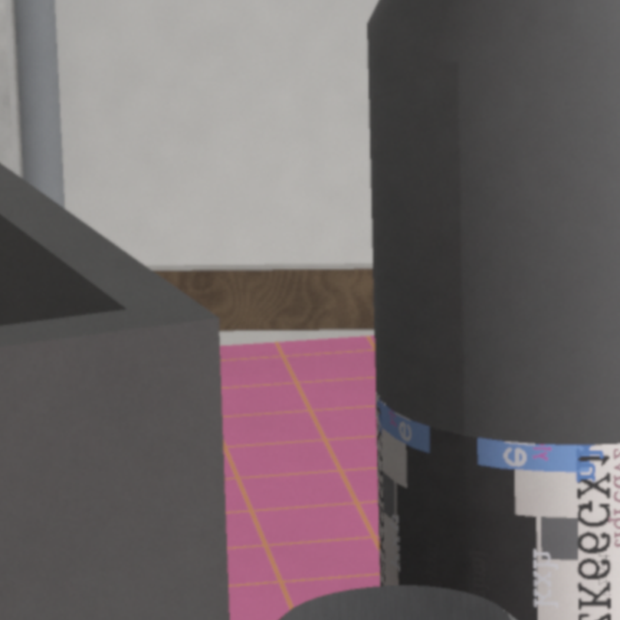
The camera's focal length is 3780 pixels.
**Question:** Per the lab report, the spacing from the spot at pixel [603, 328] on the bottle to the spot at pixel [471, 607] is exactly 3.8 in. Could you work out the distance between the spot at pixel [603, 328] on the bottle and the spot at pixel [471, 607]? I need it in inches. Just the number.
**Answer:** 3.8

